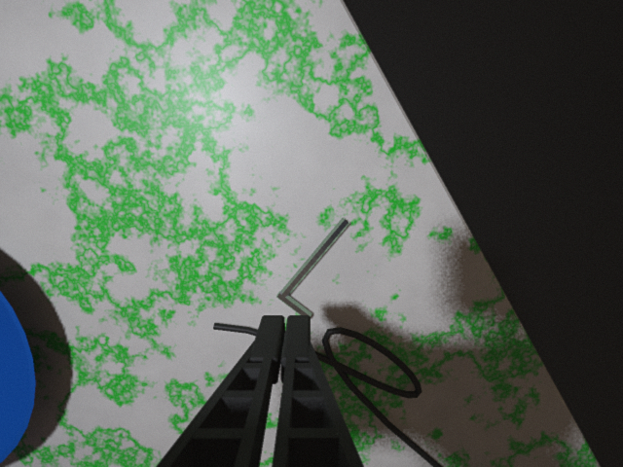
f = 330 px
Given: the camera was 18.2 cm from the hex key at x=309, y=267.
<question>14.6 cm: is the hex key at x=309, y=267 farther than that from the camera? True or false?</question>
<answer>true</answer>
